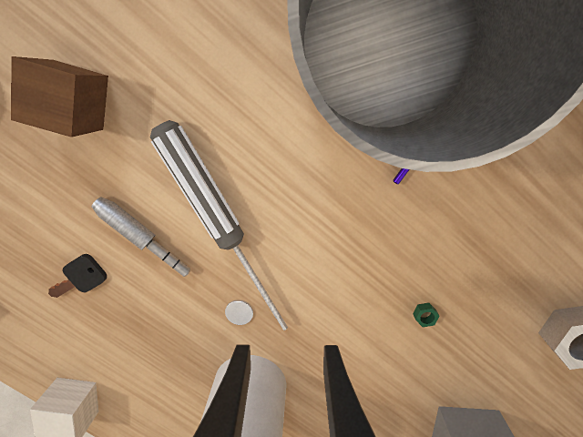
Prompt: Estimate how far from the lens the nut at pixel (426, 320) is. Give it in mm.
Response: 234 mm.

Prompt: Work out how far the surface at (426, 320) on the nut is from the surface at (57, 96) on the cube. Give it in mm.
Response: 238 mm.

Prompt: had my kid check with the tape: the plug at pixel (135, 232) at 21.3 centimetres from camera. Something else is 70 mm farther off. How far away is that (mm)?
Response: 283 mm.

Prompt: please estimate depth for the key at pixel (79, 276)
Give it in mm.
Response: 234 mm.

